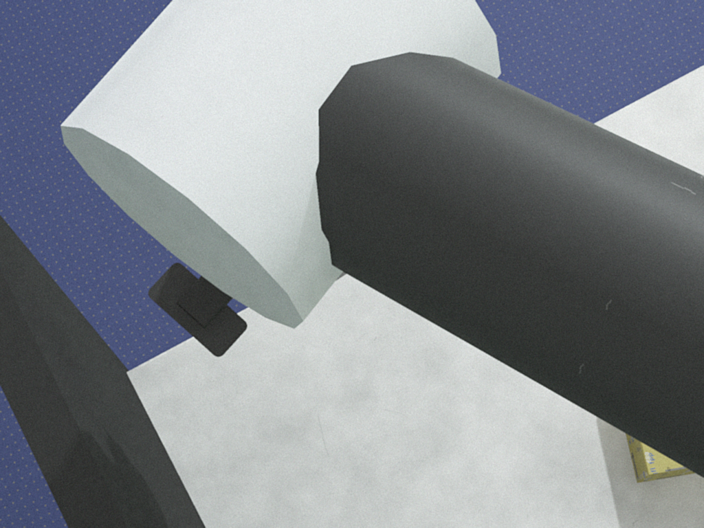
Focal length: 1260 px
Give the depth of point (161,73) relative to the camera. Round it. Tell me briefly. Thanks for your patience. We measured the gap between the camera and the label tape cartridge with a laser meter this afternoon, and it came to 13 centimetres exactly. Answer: Maybe 37 centimetres.
